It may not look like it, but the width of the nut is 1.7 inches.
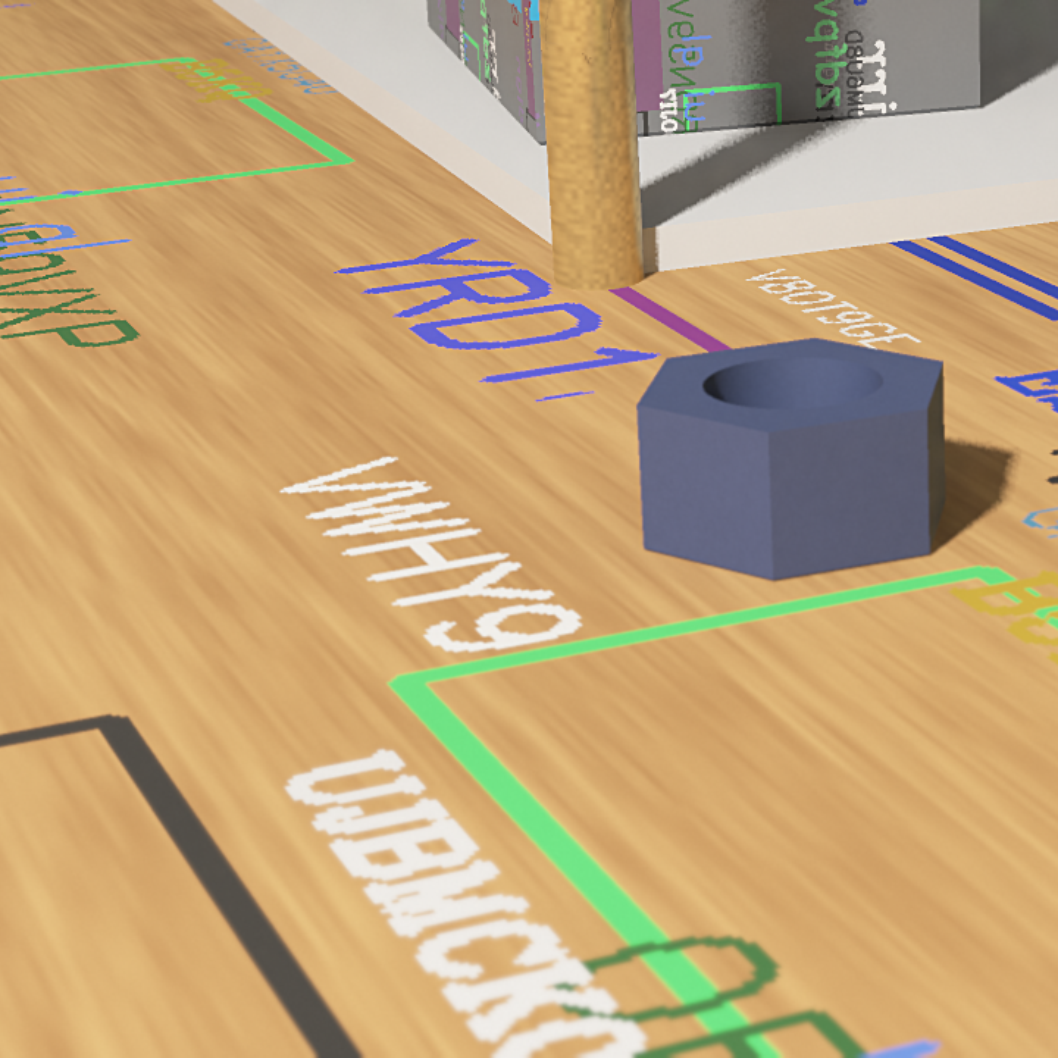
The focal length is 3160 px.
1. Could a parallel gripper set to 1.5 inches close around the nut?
no
